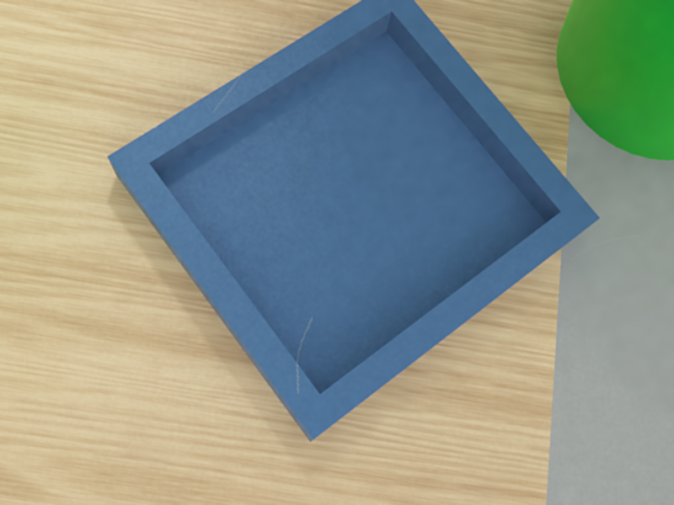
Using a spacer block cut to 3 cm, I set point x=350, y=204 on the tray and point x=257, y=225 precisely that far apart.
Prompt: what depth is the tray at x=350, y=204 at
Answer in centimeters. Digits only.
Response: 24.2

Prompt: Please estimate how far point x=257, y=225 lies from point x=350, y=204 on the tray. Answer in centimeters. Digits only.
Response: 3

